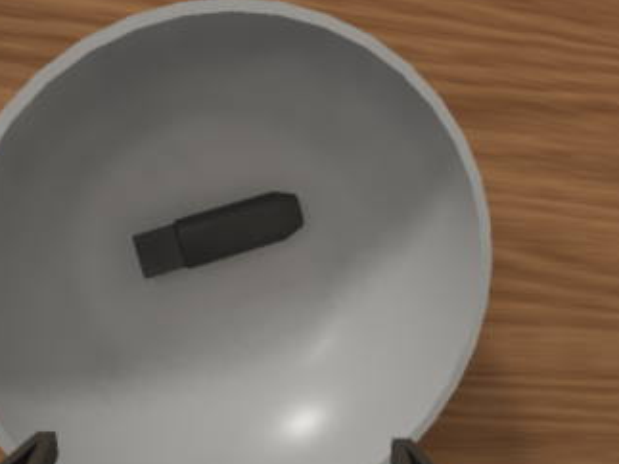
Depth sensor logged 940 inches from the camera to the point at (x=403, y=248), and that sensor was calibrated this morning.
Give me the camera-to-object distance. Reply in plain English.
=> I think there's been a mix-up: it looks like 8.8 inches, not 940 inches.
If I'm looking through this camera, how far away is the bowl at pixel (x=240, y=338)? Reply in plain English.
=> Close to 9 inches.
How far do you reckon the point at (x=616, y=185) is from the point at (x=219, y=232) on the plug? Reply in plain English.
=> About 5.4 inches apart.
